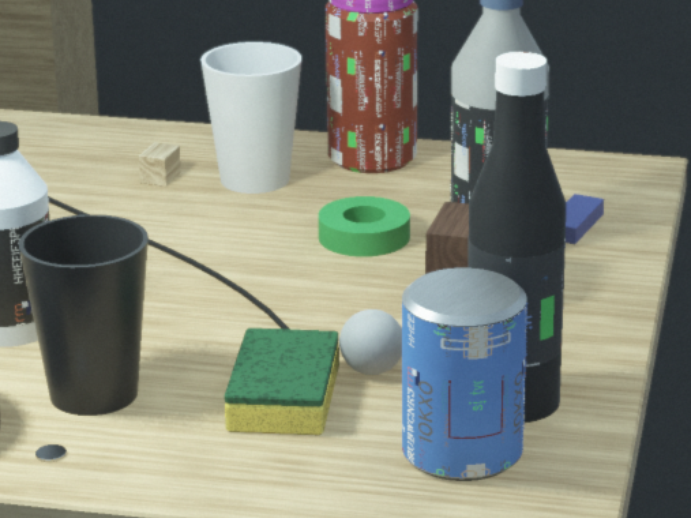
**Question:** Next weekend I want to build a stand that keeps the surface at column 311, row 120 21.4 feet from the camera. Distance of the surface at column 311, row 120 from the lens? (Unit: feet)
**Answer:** 14.1

